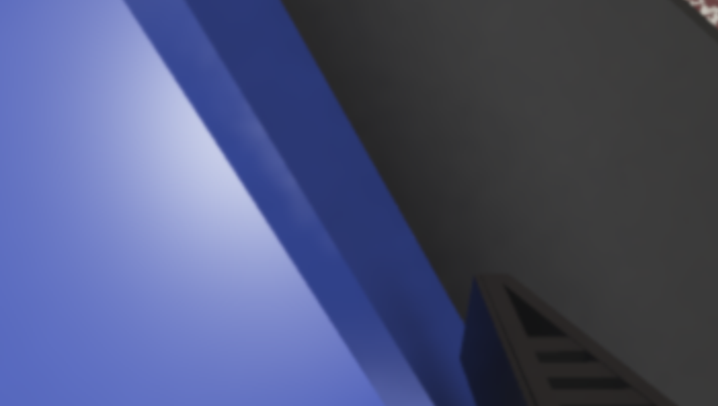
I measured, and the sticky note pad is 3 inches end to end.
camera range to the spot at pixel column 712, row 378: 9.6 inches
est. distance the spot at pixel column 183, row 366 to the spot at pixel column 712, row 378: 4.6 inches
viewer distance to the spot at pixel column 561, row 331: 4.7 inches
